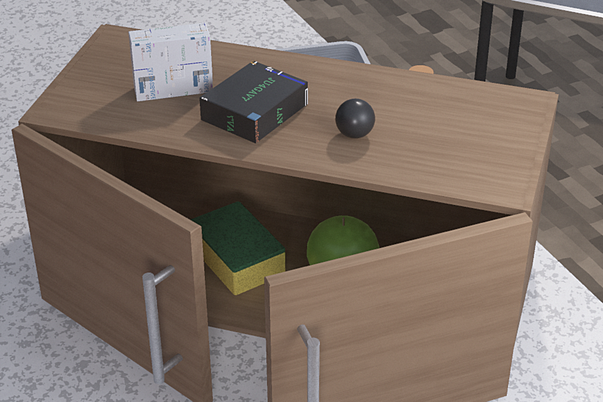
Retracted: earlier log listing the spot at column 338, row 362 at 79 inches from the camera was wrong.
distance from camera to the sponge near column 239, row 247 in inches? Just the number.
53.9
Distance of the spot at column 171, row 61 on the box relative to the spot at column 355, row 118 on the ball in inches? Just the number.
8.1
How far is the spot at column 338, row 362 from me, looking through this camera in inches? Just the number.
44.4
